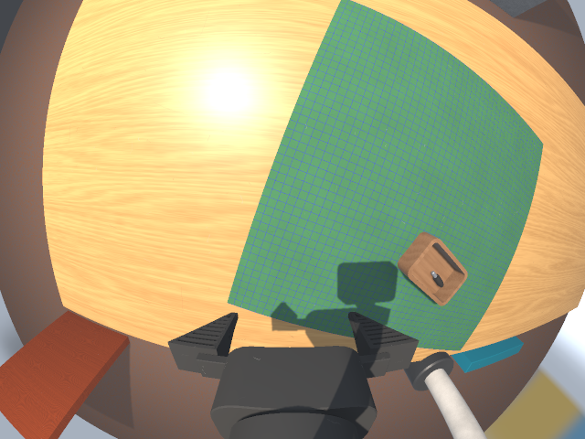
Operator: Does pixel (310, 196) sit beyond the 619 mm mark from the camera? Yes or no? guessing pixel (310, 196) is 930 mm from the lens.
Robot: no
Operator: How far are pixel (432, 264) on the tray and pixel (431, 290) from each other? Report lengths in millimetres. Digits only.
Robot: 42
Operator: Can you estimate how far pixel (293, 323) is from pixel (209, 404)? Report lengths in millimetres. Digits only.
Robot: 2103
